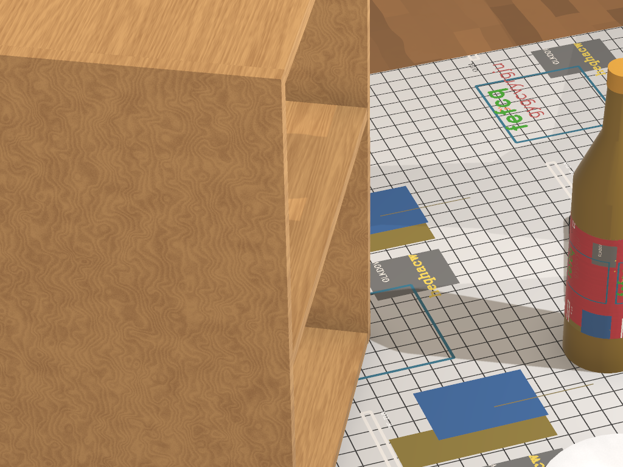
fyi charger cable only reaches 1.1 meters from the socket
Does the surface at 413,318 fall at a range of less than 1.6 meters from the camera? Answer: nope
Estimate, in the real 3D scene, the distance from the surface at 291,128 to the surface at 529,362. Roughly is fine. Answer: approximately 0.3 meters
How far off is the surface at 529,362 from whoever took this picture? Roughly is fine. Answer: approximately 2 meters
